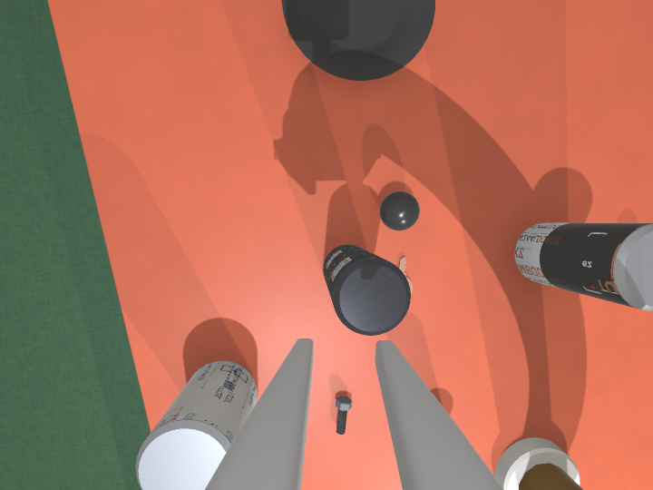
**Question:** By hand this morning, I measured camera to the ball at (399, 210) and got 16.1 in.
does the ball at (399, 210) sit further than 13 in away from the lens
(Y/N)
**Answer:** Y

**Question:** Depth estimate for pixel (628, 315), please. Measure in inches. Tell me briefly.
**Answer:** Depth: 19.6 in.

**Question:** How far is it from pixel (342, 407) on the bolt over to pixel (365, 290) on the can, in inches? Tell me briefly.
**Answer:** Straight line: 10.2 in.

